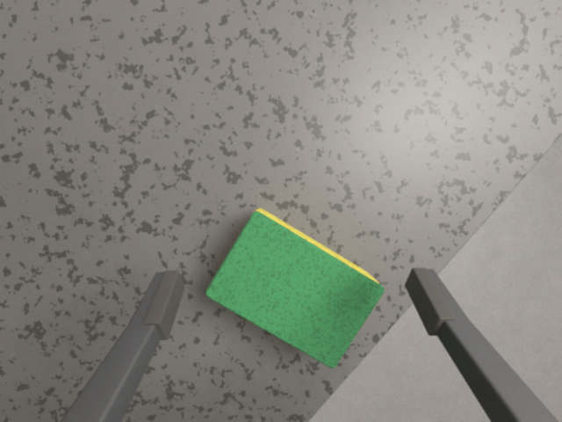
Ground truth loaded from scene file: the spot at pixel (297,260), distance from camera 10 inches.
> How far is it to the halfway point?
5 inches.
